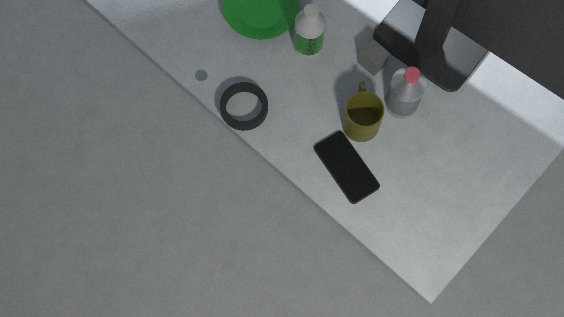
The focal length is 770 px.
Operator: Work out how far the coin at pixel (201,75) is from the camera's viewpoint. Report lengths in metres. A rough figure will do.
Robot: 1.6 meters
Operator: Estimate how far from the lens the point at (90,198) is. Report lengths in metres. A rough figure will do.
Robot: 2.2 meters
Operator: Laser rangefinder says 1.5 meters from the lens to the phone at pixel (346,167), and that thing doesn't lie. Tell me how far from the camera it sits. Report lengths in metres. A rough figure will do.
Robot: 1.5 meters
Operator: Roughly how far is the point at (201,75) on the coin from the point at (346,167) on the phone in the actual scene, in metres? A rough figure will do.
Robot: 0.4 meters
